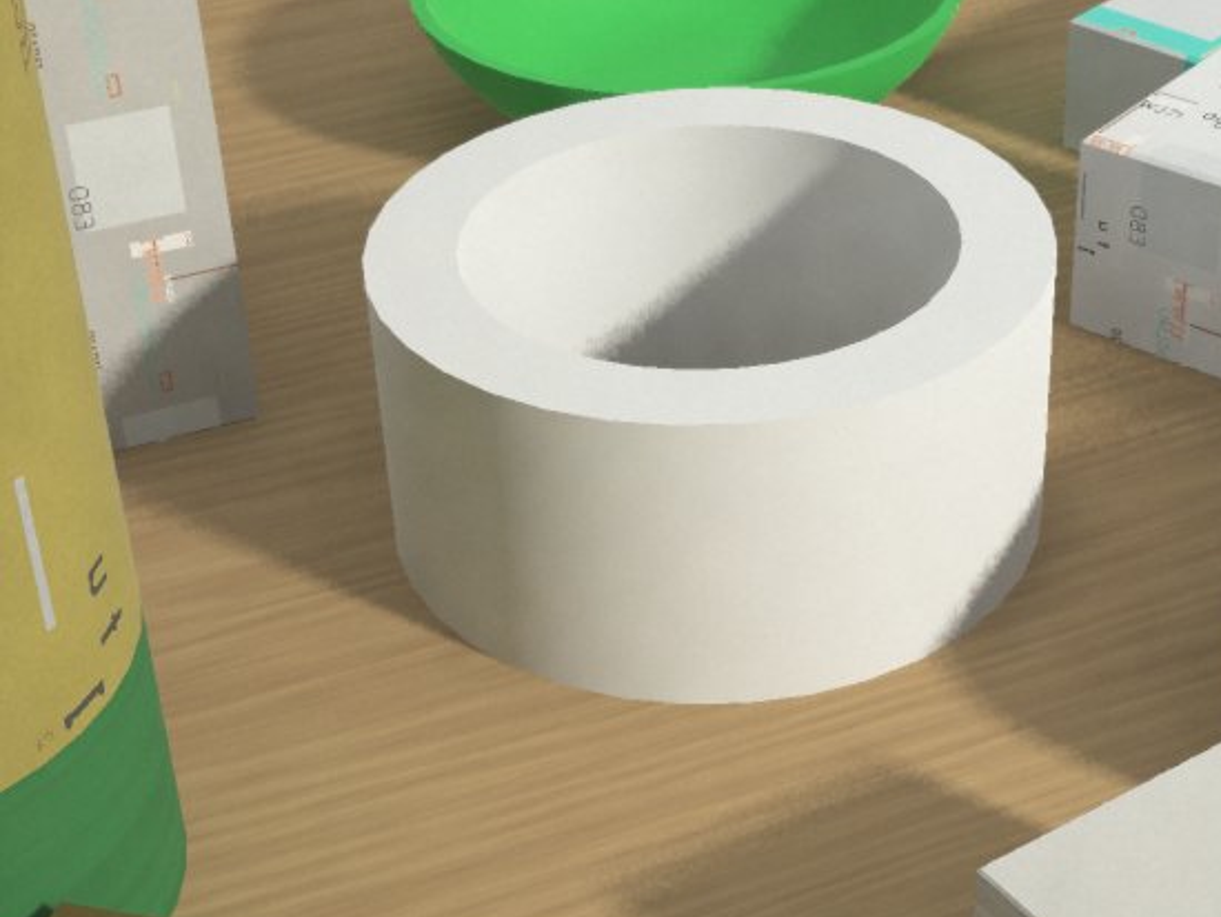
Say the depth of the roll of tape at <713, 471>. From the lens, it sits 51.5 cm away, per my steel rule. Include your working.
Distance ≈ 51.5 cm (given)
So the depth is 51.5 cm.
